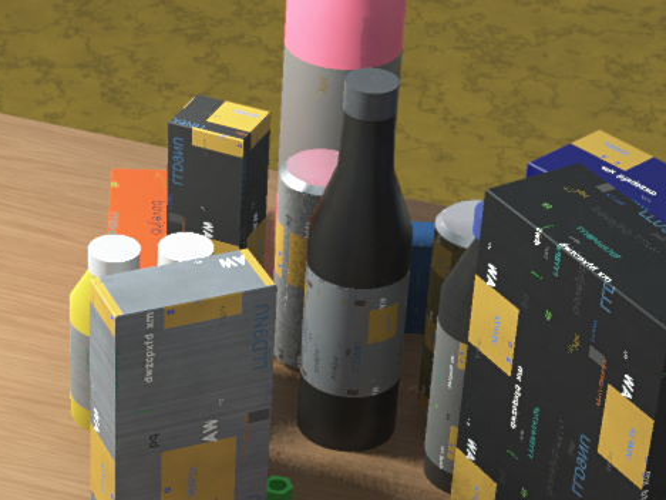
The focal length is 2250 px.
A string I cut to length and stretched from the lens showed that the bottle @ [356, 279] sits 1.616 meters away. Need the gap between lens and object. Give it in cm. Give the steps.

Distance ~ 161.6 cm, as given
There's nothing to calculate: the depth is 161.6 cm.
